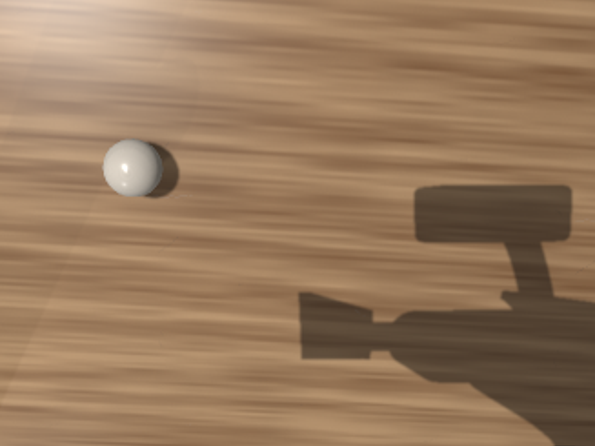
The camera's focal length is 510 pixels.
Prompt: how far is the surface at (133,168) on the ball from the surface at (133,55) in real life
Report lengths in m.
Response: 0.054m

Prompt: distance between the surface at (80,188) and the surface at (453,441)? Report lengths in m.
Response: 0.253m

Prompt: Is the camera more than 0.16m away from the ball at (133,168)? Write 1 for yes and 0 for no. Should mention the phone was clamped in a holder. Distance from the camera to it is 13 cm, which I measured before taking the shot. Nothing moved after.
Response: 0

